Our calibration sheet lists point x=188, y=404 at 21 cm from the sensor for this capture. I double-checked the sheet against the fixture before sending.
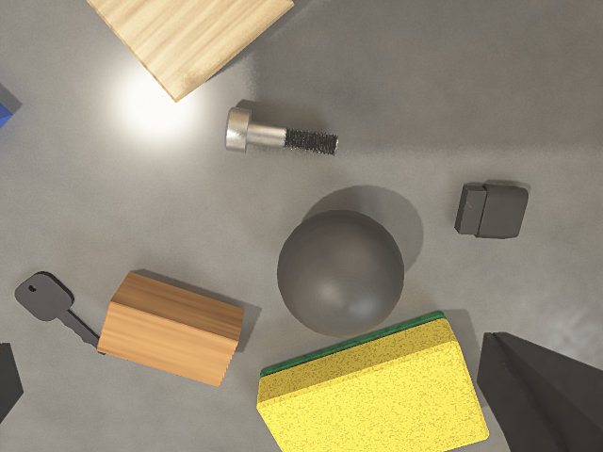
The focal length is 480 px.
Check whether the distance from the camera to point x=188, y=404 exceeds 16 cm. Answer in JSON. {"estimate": true}
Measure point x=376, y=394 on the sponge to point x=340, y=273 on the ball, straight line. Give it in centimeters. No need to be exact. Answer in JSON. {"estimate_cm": 7}
